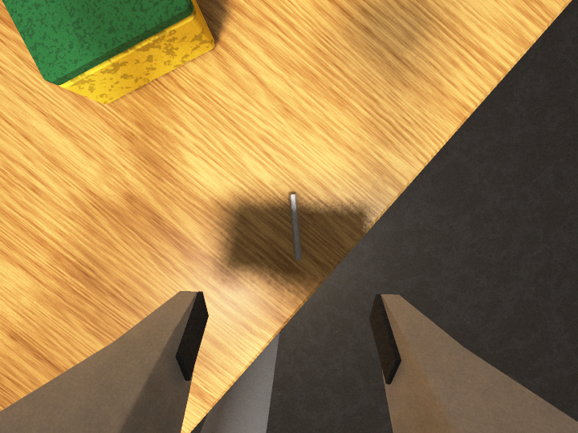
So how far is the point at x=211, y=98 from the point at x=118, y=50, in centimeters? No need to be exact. 4
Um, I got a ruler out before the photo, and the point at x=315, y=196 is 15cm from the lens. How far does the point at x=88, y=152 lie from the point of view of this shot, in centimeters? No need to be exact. 15
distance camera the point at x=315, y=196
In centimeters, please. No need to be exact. 15
